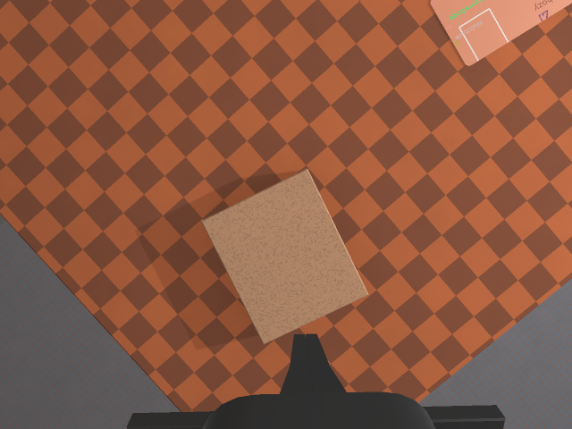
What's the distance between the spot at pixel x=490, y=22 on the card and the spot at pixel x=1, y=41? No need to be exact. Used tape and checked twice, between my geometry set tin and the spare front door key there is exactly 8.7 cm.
~35 cm
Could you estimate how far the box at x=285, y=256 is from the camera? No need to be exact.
Roughly 27 cm.
